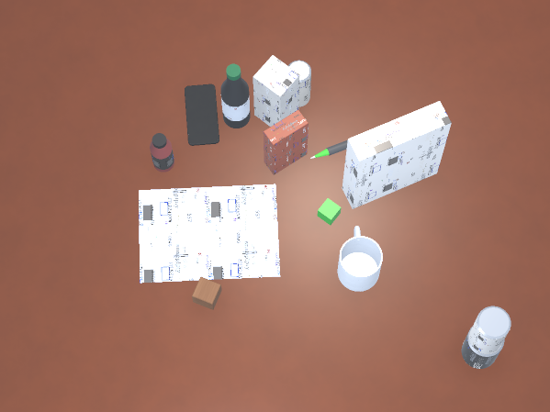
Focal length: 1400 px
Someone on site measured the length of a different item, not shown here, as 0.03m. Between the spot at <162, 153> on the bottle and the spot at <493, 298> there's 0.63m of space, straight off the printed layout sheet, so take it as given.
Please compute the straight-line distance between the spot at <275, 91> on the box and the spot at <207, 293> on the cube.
0.37m
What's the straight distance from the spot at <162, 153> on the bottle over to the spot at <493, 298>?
0.63m
